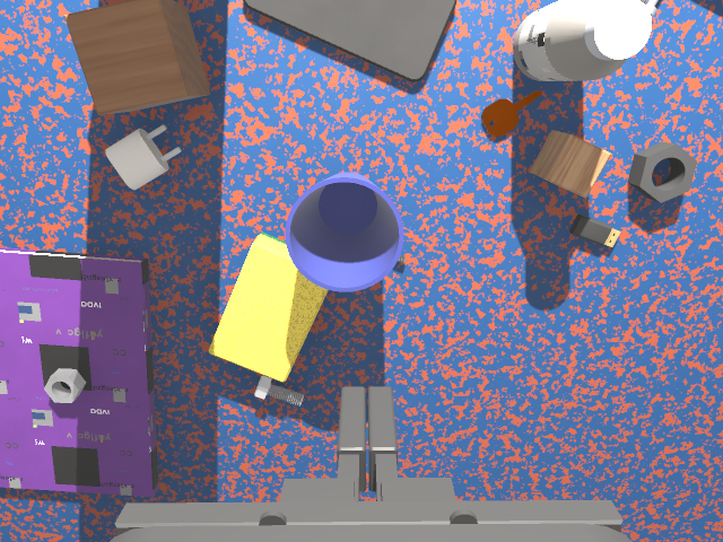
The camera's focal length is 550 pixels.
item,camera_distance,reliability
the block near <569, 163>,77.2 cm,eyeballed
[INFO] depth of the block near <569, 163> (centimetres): 38.8
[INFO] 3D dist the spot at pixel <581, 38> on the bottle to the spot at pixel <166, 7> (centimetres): 25.3
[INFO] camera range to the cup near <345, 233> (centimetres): 44.6
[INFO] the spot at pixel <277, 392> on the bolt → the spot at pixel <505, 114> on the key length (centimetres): 29.7
